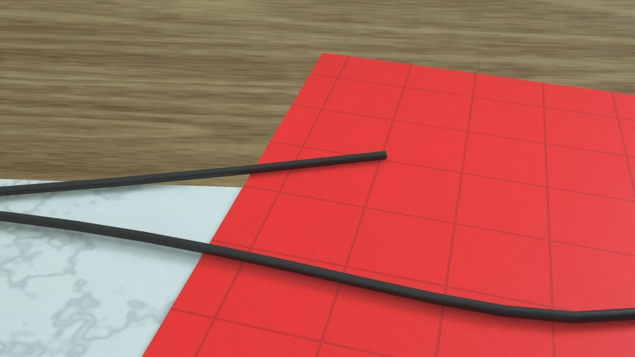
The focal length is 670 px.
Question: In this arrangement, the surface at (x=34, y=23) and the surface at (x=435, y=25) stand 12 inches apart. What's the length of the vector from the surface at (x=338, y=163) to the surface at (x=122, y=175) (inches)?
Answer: I get 16.4 inches.

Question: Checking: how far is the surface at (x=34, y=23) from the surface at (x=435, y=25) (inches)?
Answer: I get 12 inches.

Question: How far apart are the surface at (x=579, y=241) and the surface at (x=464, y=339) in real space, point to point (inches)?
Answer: It comes to 2.1 inches.

